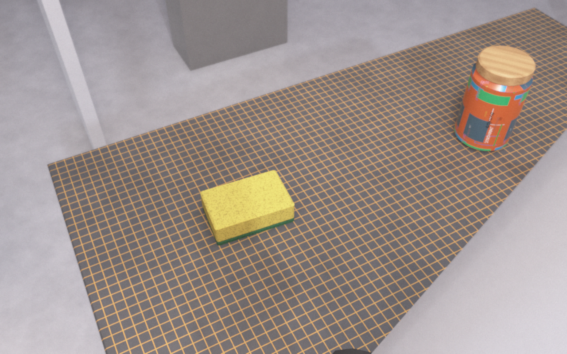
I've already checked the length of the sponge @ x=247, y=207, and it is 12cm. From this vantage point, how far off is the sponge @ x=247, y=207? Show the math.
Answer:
Actual span ≈ 12.0 cm (given)
Endpoints: (206, 219), (288, 193)
Span in pixels = sqrt((288 - 206)^2 + (219 - 193)^2) = 86 px
Focal length ≈ 540 px
Distance from the camera = focal length * actual span / span in pixels = 540 * 12.0 / 86 = 75.3 cm
